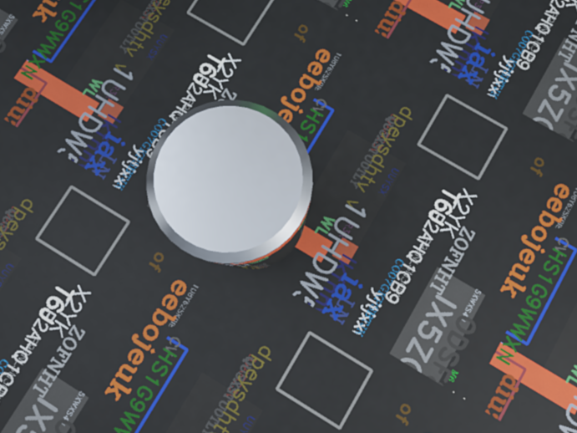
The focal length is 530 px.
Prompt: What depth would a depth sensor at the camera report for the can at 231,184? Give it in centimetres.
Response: 20.4 cm.

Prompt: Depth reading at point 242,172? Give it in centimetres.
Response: 20.5 cm.

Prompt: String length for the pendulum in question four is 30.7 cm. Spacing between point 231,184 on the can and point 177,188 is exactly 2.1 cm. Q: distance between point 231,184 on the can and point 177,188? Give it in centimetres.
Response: 2.1 cm.

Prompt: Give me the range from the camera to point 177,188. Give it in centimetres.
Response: 20.3 cm.

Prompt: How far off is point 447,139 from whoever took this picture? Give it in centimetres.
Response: 32.9 cm.

